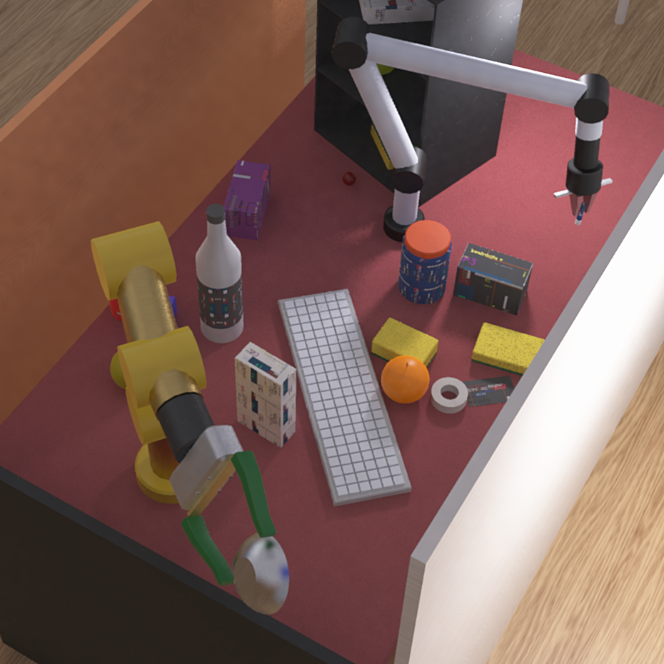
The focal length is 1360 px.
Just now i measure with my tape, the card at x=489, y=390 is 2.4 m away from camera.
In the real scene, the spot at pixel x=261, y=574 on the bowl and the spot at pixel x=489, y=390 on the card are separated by 0.8 m, point to point.
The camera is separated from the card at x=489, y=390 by 2.4 m.
